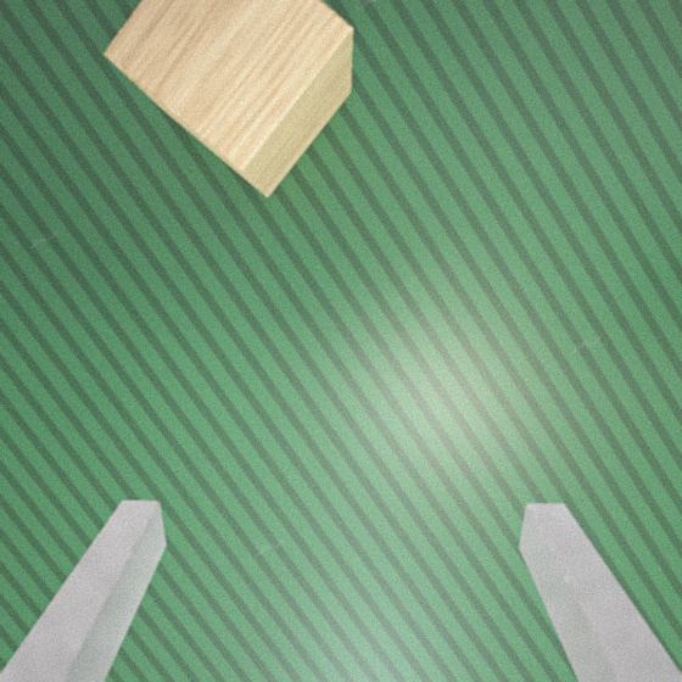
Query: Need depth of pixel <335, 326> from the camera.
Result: Looks like 0.232 m.
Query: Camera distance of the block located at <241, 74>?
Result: It's roughly 0.163 m from the lens.
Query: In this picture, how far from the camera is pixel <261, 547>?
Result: The camera is 0.246 m from pixel <261, 547>.
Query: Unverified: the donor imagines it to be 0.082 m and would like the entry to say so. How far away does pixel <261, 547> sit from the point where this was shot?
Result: I'd say 0.246 m.
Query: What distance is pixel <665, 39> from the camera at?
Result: Looks like 0.216 m.
